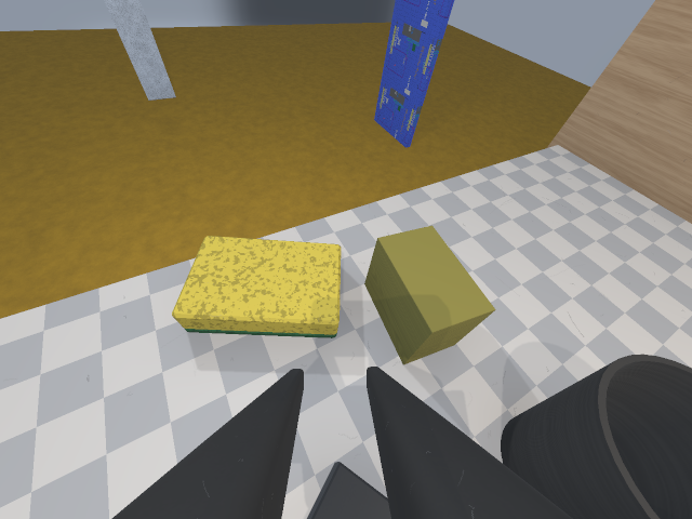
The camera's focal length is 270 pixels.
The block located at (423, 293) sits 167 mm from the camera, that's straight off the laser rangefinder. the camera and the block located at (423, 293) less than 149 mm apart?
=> no
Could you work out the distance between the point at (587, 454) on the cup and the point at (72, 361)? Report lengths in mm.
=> about 289 mm
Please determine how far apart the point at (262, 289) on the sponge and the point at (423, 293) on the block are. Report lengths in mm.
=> about 113 mm
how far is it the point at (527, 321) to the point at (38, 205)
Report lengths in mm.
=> about 2038 mm
